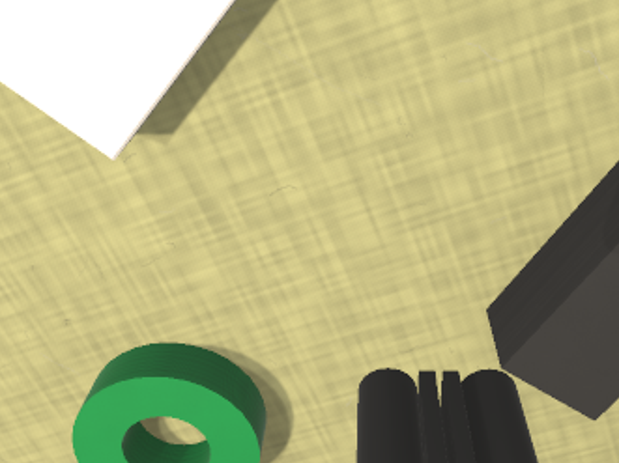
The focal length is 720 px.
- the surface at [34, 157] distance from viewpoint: 0.237 metres
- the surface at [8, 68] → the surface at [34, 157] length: 0.043 metres
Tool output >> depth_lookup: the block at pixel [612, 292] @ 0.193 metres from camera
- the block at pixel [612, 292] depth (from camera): 0.193 metres
